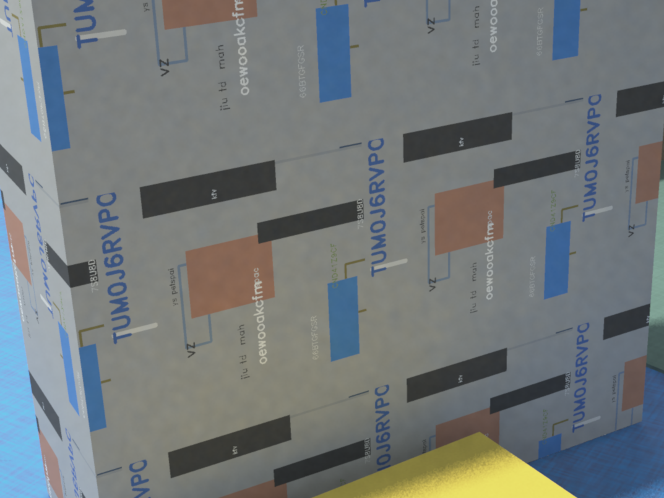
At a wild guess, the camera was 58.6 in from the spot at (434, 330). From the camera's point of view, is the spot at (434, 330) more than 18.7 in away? No
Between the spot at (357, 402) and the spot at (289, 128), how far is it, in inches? About 3.1 in.
